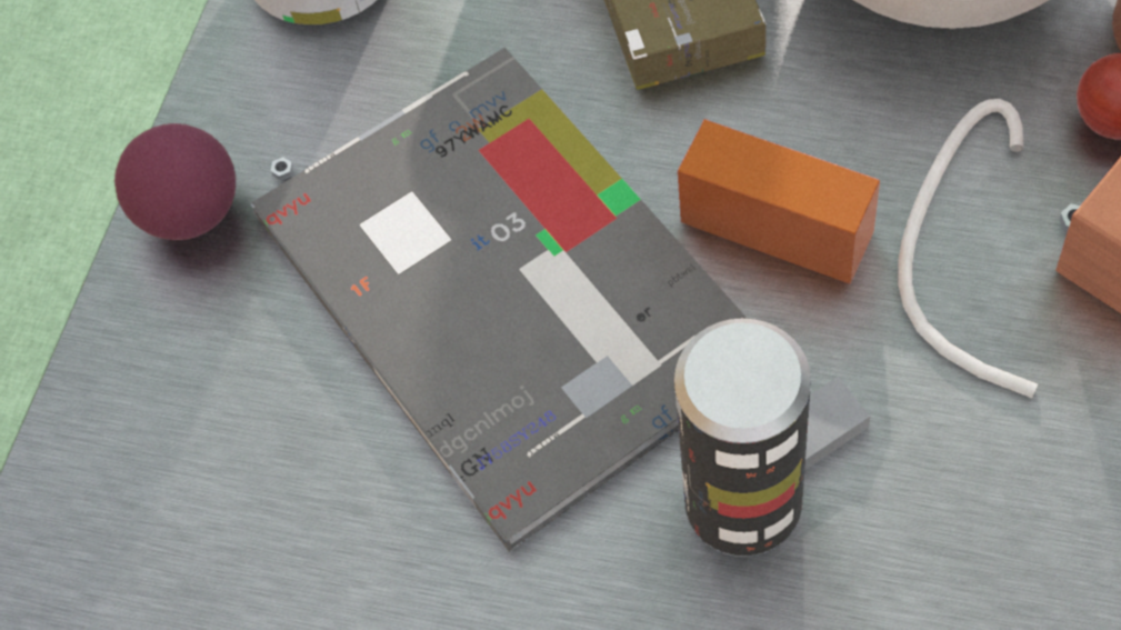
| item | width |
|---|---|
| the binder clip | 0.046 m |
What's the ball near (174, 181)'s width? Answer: Roughly 0.055 m
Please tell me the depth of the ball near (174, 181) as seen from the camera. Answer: Roughly 0.823 m
